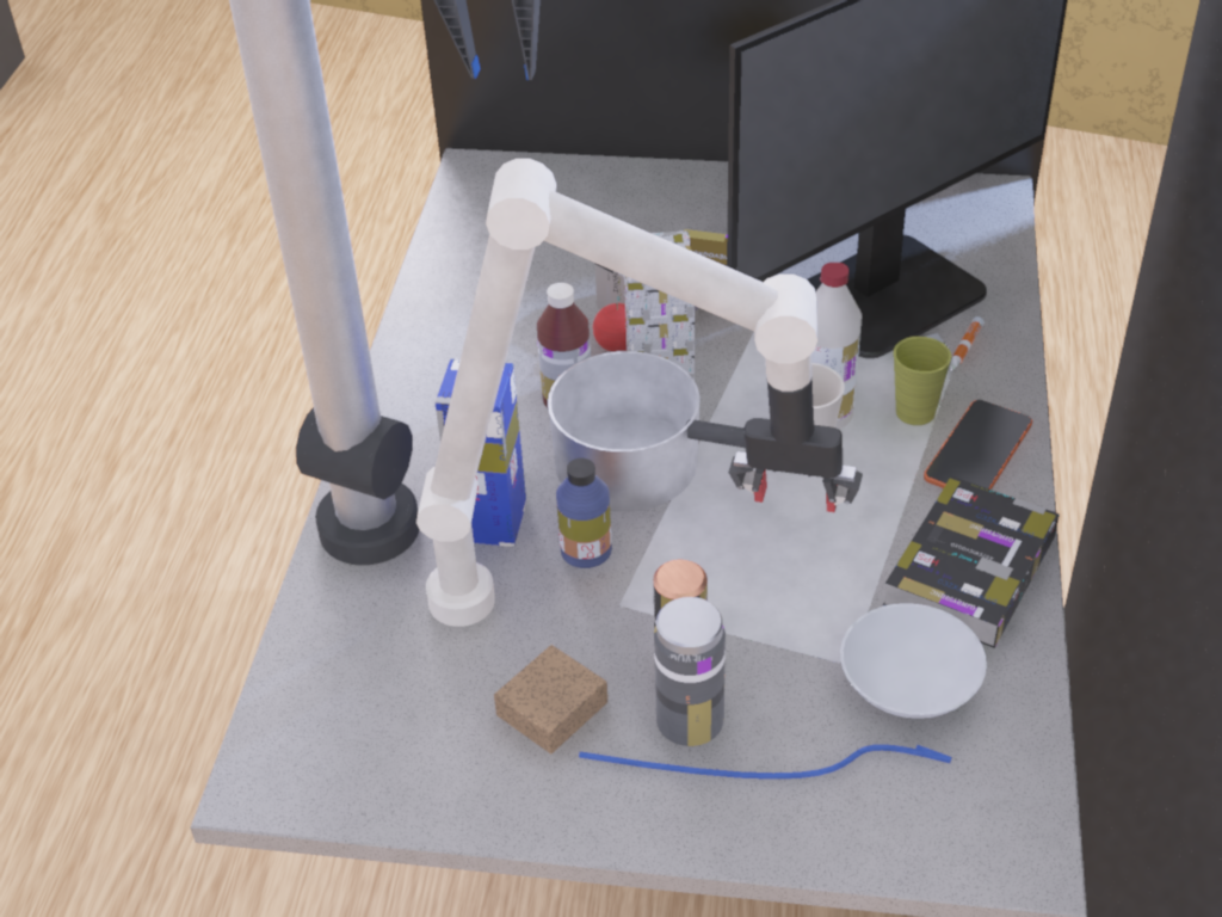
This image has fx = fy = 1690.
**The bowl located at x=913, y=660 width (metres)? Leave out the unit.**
0.14

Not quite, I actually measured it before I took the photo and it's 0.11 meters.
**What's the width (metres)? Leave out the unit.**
0.11

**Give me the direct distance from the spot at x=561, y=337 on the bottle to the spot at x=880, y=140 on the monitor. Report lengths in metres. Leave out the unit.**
0.34

